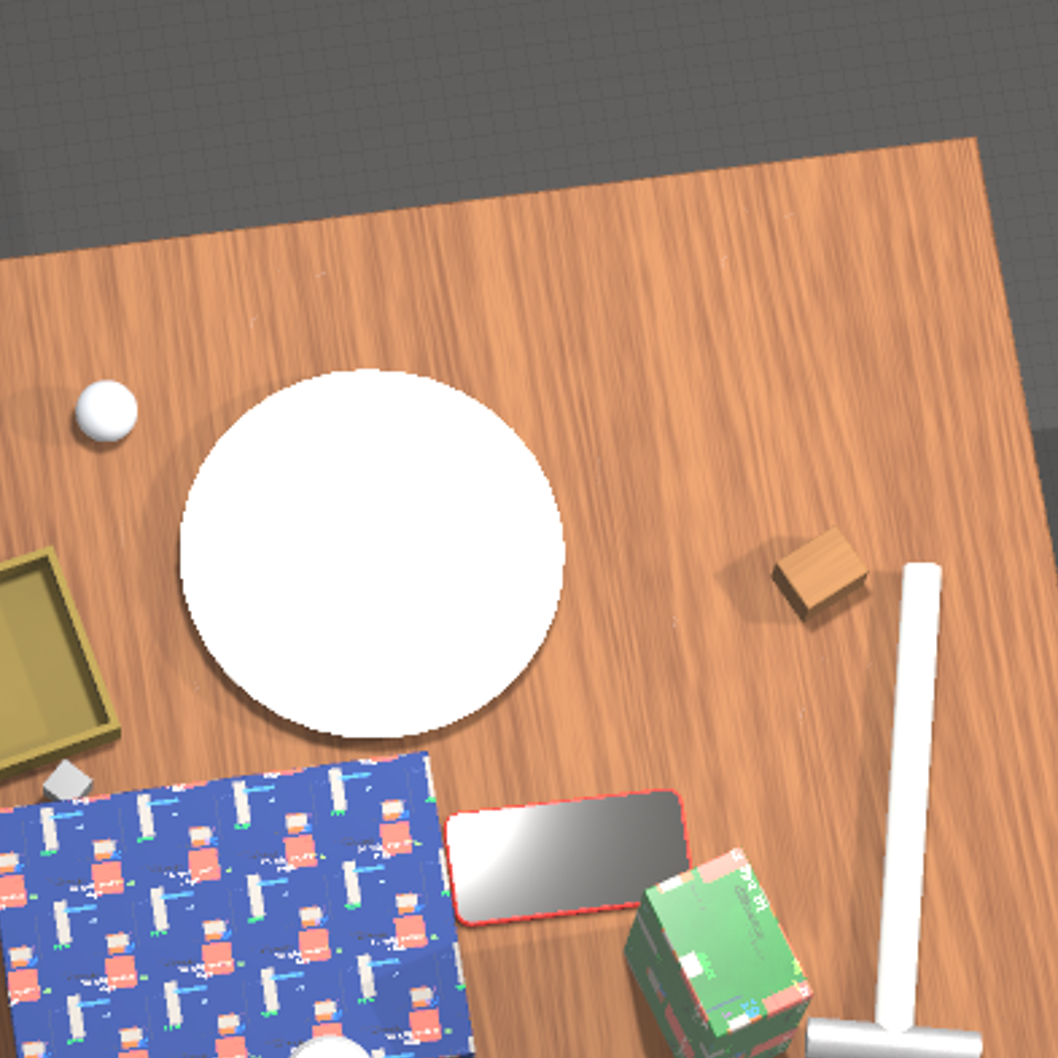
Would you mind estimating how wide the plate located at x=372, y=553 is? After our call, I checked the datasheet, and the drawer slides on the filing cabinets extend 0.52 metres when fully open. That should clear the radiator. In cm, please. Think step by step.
Distance ~ 388.7 cm
Opposite edges: (181, 553), (561, 553)
Apparent size = 561 - 181 = 380 px
Focal length ~ 6010 px
True size = distance * apparent size / focal length = 388.7 * 380 / 6010 = 24.6 cm
